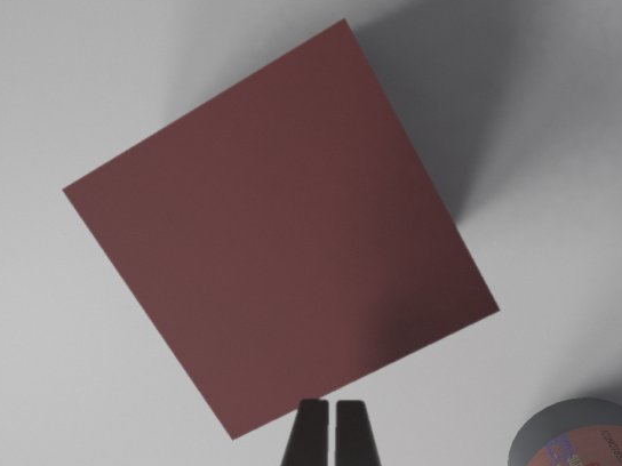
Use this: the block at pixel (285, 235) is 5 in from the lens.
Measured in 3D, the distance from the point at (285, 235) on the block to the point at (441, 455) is 5 in.
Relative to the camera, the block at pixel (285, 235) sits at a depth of 5 in.
